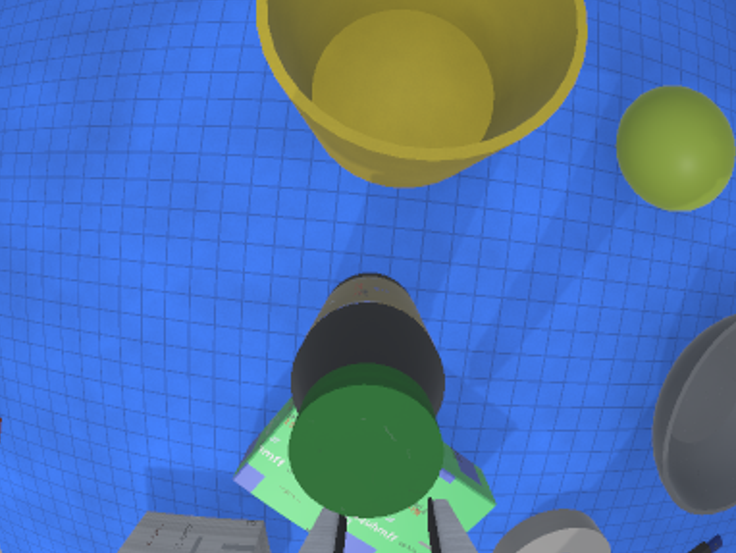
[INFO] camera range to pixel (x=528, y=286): 206 mm
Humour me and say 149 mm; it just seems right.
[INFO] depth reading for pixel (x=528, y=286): 206 mm
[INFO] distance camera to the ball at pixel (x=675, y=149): 148 mm
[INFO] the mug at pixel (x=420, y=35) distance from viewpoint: 189 mm
